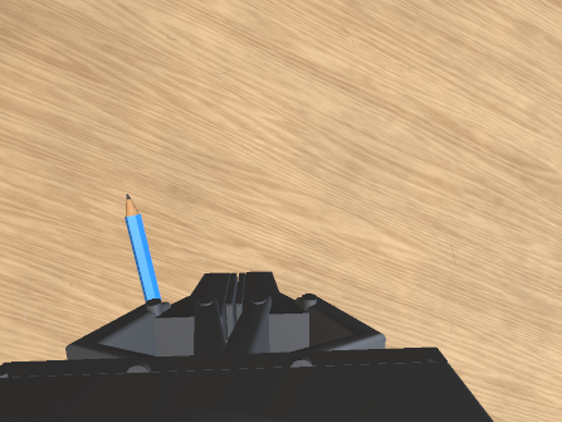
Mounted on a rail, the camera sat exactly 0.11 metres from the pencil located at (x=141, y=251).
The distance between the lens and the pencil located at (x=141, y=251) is 0.11 metres.
